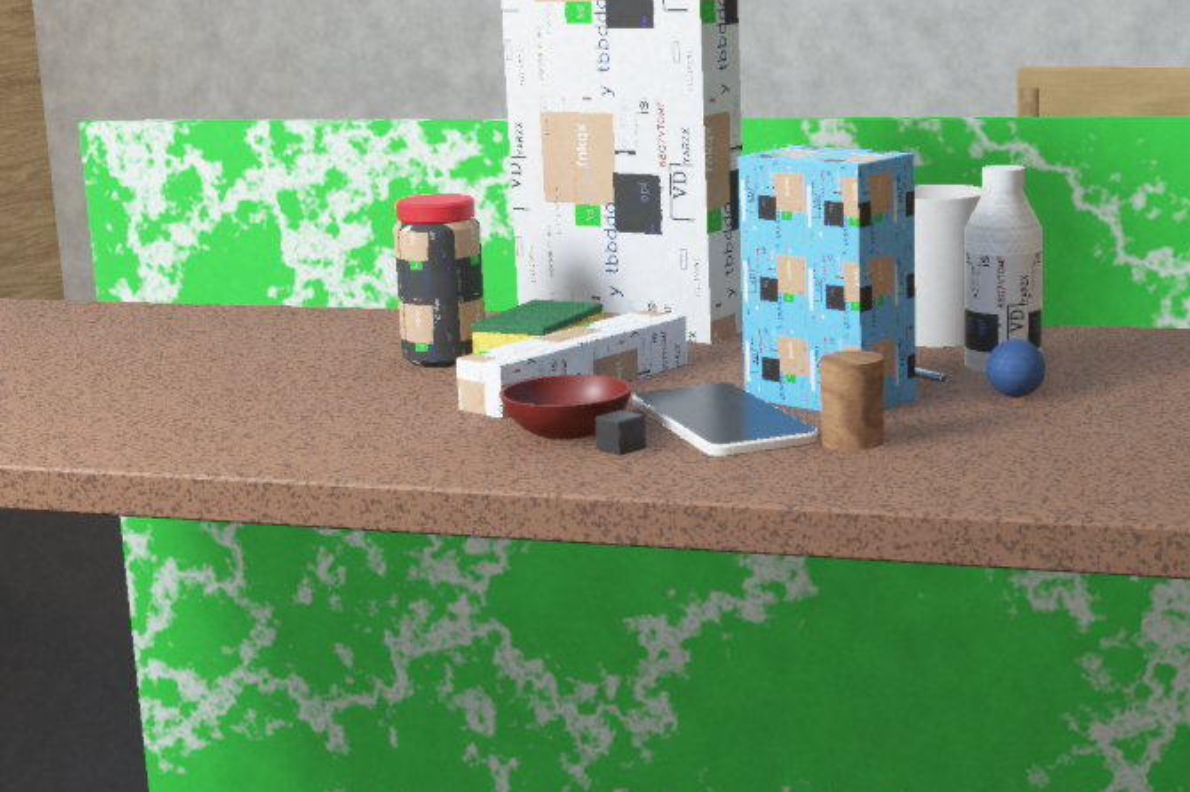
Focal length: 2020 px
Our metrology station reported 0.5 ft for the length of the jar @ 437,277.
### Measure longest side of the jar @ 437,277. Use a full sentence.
The span of the jar @ 437,277 along its longest direction is 0.5 ft.

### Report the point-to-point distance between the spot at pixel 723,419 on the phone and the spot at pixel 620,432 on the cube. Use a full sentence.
As the crow flies, the spot at pixel 723,419 on the phone to the spot at pixel 620,432 on the cube is 0.3 ft.

